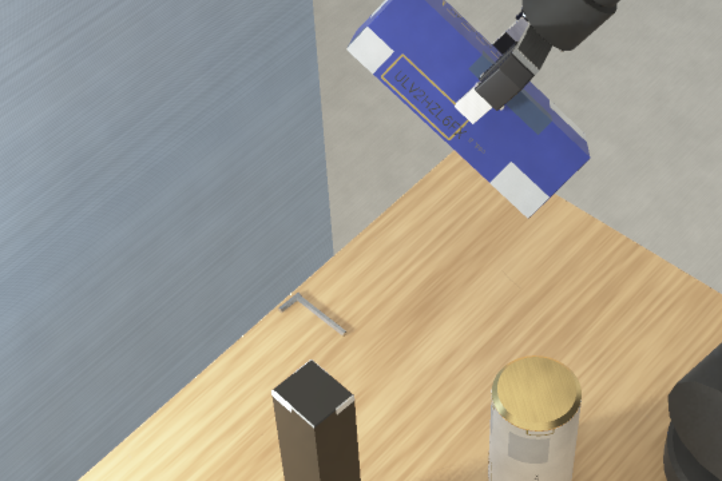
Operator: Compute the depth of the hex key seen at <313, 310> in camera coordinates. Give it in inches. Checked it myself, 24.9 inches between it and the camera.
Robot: 24.9 inches
